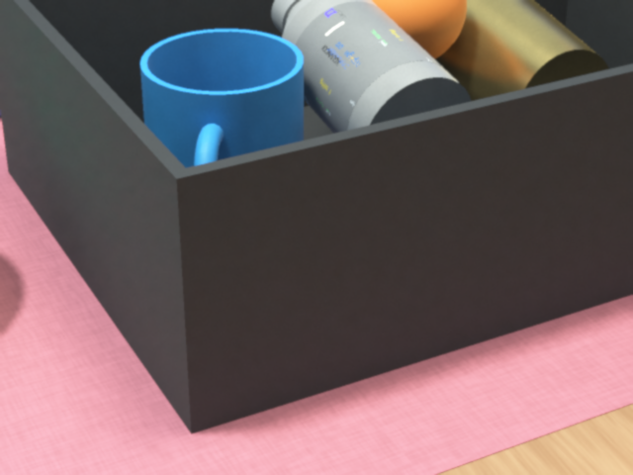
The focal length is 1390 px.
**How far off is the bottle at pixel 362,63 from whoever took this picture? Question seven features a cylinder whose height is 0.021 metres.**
0.645 metres.

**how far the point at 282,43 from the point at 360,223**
0.137 metres.

